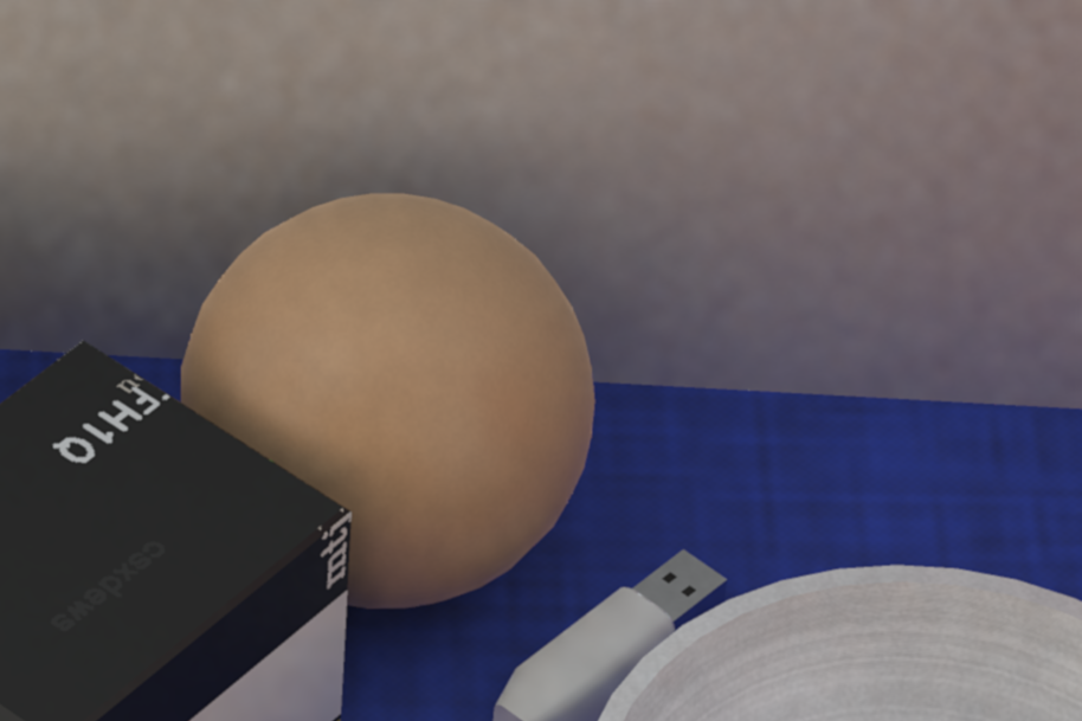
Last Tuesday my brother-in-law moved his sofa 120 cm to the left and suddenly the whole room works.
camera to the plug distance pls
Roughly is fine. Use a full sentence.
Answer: Seen from the camera, the plug lies at a depth of 75 cm.
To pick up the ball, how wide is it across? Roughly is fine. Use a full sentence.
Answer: The ball measures 6 cm across.
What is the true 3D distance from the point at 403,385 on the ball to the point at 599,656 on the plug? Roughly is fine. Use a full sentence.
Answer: Going straight from the point at 403,385 on the ball to the point at 599,656 on the plug covers 5 cm.
